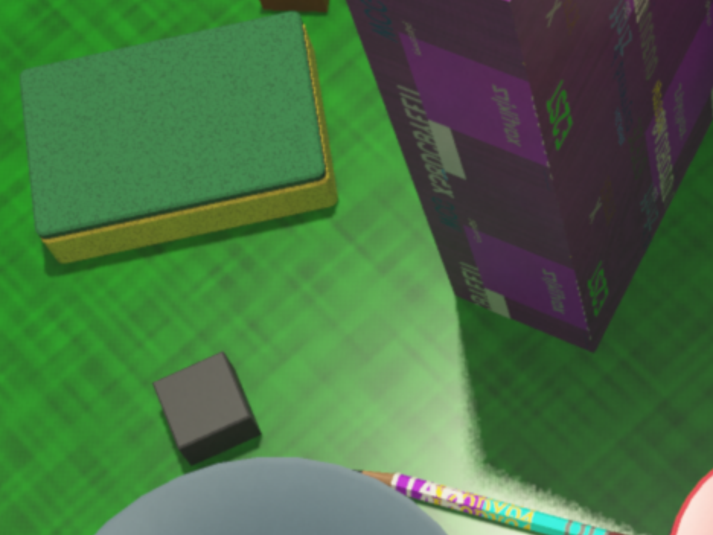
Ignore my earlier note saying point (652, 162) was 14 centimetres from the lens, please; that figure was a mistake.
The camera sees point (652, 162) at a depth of 81.3 centimetres.
